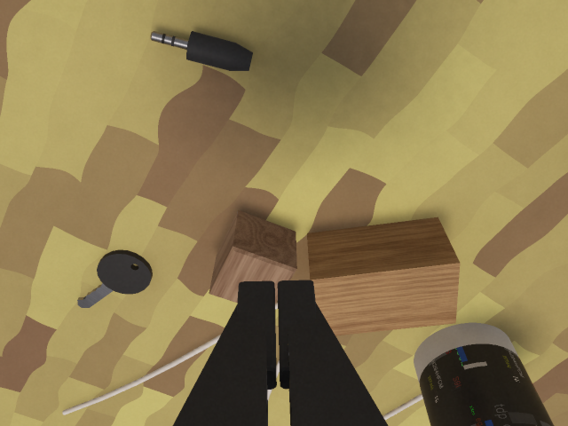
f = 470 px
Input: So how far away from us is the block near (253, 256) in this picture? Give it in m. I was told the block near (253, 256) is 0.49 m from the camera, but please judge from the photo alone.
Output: 0.198
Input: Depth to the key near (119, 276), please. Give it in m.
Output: 0.239
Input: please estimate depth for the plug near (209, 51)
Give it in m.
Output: 0.17
